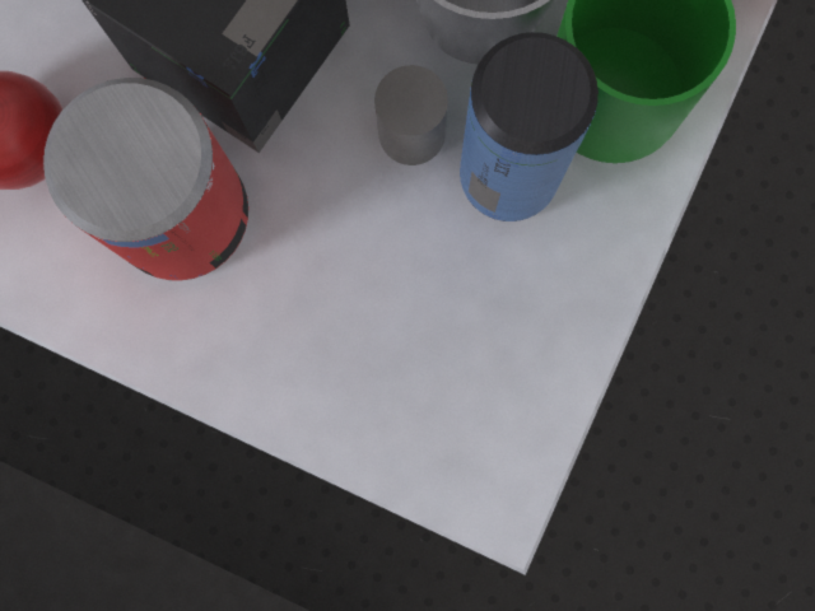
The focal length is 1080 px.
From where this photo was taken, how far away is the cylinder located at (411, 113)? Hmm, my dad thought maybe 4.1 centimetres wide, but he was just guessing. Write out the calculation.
Actual size ≈ 3.4 cm
Edges: (376, 115), (446, 115)
Size in pixels = 446 - 376 = 70 px
Depth = focal length × actual size / size in pixels = 1080 × 3.4 / 70 = 52.5 cm
